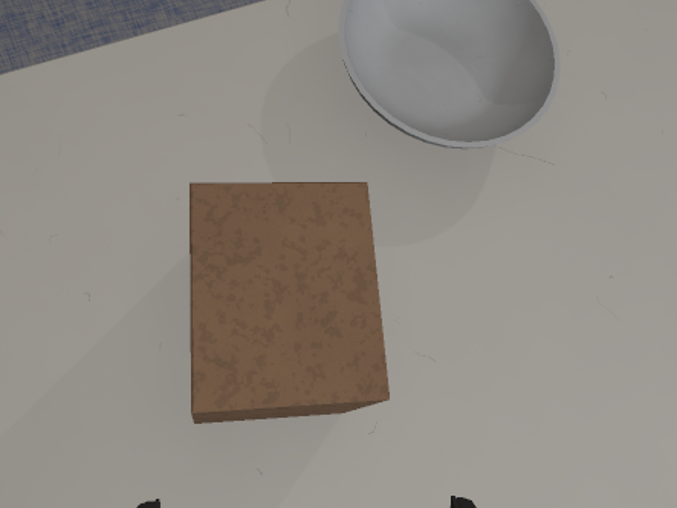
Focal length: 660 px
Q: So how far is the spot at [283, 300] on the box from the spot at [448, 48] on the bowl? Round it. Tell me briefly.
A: Around 20 cm.
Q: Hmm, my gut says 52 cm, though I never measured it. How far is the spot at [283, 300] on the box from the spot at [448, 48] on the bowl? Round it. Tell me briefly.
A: roughly 20 cm
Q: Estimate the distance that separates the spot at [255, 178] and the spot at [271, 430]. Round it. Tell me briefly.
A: About 12 cm, straight-line.
